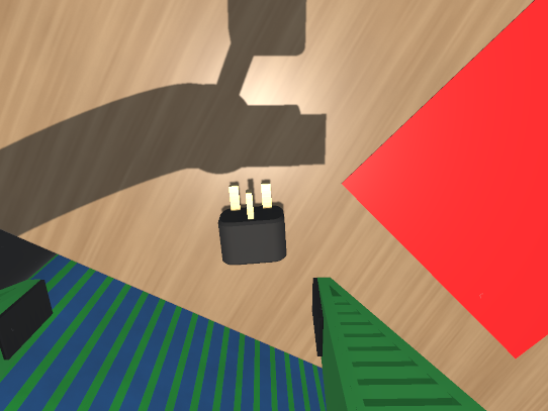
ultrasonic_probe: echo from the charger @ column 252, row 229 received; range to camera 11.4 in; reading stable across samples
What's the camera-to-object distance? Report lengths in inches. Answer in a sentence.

It's 11.4 in away.

